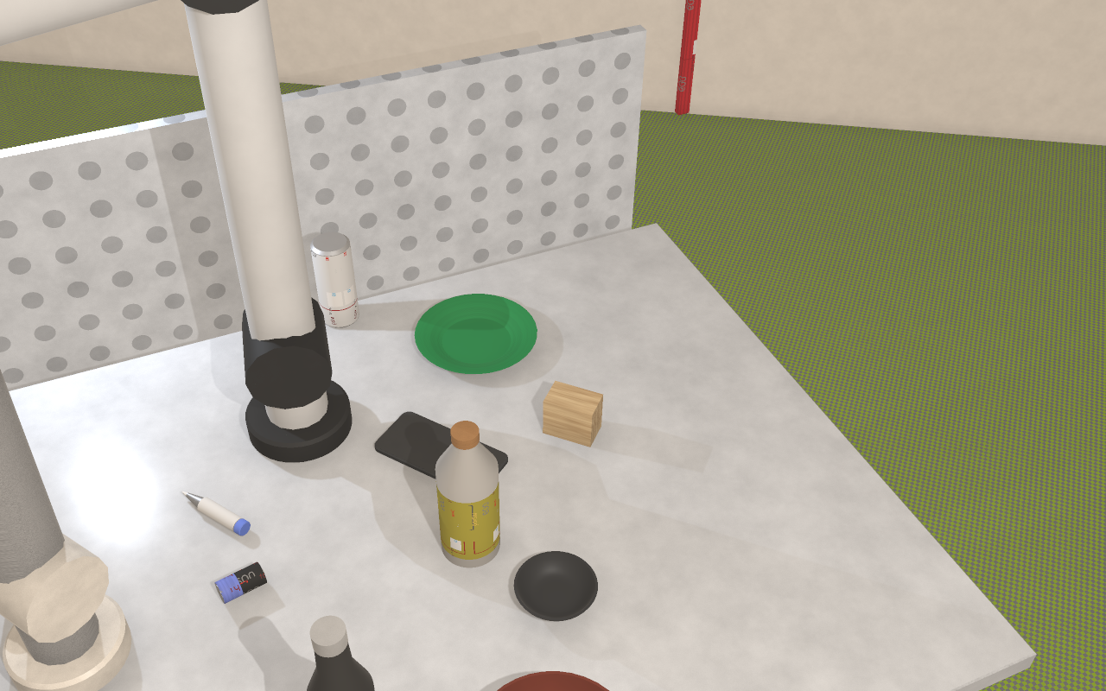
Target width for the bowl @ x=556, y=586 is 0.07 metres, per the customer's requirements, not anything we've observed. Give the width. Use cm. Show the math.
Distance from the camera ~ 124.5 cm
Edge pixels: (514, 586), (597, 586)
Size in the image = 597 - 514 = 83 px
Focal length ~ 1130 px
Physical size = distance from the camera * size in the image / focal length = 124.5 * 83 / 1130 = 9.1 cm
